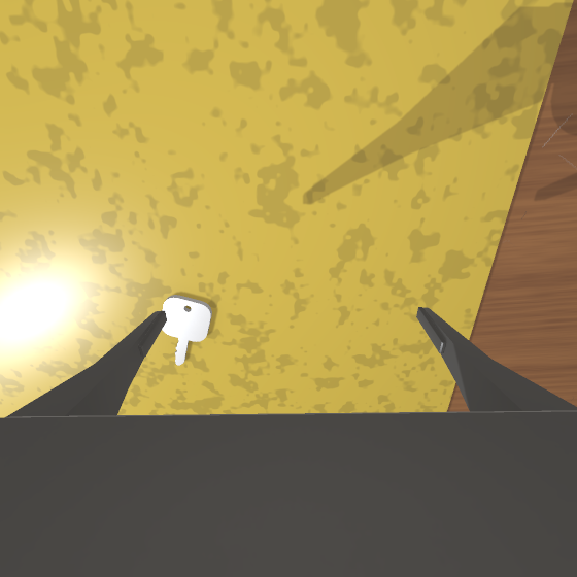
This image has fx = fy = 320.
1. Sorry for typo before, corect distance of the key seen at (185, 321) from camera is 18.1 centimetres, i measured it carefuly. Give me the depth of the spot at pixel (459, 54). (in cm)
12.5 centimetres
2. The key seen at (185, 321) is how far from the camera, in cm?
18.1 centimetres
